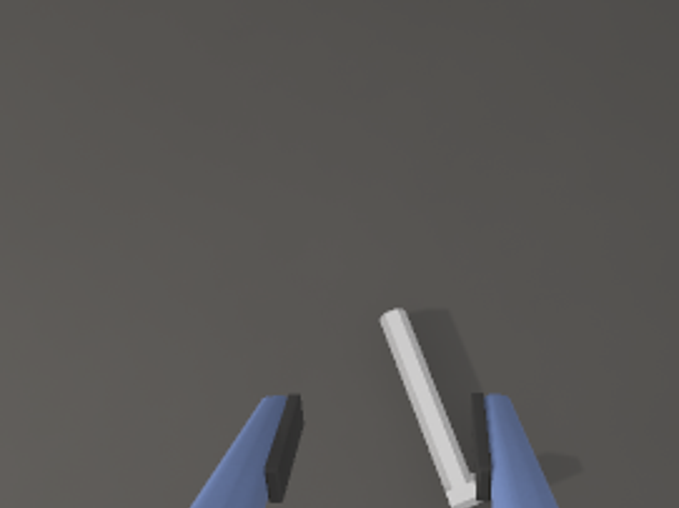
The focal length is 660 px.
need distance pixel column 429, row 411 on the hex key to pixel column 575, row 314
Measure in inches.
approx. 2.3 inches

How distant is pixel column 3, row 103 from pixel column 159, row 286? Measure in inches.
approx. 3.9 inches

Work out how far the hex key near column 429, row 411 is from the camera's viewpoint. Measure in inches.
approx. 7.8 inches

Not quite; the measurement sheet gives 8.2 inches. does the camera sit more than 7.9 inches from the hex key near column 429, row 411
yes

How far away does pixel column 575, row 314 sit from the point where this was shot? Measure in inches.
approx. 8.6 inches

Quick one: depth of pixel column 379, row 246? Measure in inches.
approx. 9.4 inches

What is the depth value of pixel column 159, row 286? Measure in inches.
approx. 9.8 inches

